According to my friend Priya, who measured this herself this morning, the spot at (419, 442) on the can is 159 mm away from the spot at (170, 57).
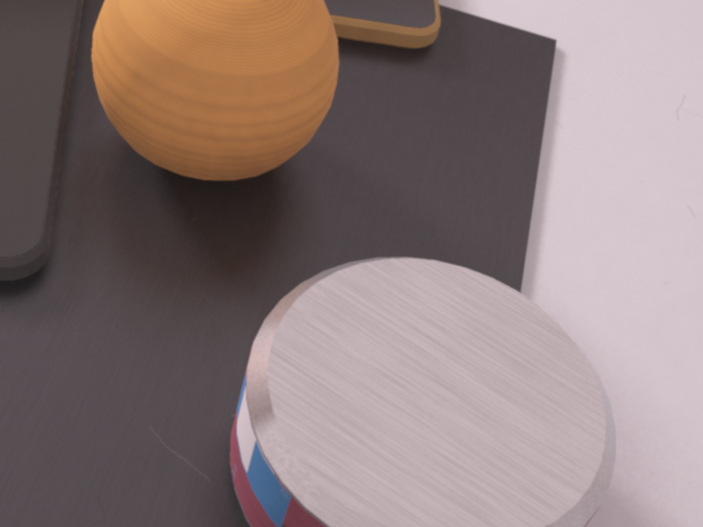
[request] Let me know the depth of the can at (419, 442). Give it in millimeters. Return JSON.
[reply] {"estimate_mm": 355}
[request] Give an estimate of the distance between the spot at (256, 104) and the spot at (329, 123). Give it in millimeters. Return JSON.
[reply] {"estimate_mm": 94}
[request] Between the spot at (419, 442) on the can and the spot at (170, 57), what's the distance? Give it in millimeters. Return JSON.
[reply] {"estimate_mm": 159}
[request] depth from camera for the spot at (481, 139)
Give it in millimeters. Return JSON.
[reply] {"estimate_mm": 528}
